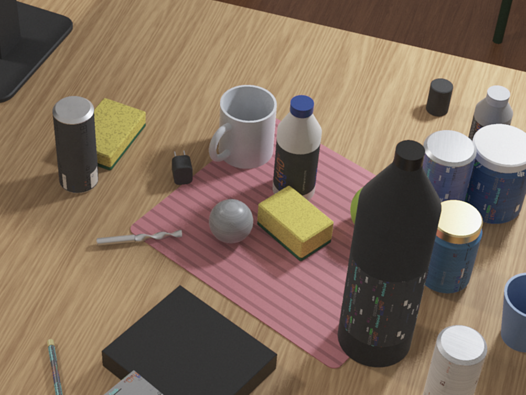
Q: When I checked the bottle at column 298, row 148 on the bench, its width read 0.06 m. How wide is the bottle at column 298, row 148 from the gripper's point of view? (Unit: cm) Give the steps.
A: True size = 6.0 cm (your figure)
No estimate is needed, so the answer is 6.0 cm.
